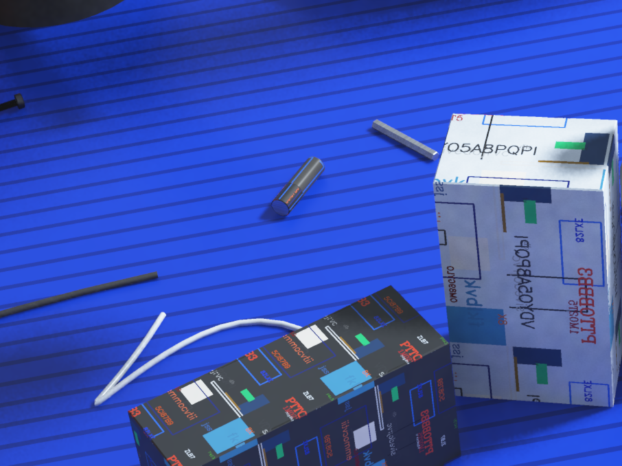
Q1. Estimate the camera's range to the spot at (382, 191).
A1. 1.54 meters

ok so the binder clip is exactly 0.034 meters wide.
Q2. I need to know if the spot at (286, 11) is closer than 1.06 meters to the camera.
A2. No

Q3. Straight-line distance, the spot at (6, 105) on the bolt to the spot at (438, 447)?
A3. 0.5 meters

